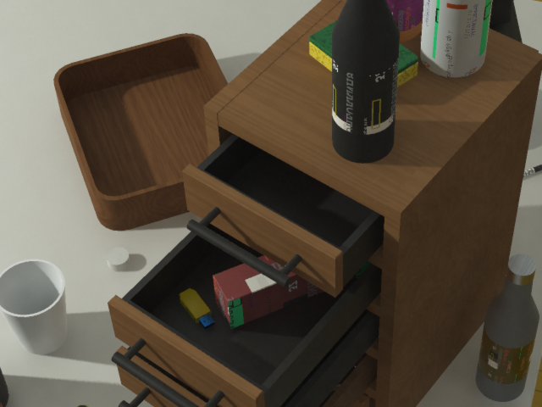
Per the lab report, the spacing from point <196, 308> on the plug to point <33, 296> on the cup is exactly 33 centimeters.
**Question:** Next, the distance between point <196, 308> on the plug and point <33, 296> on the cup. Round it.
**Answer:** 33 centimeters

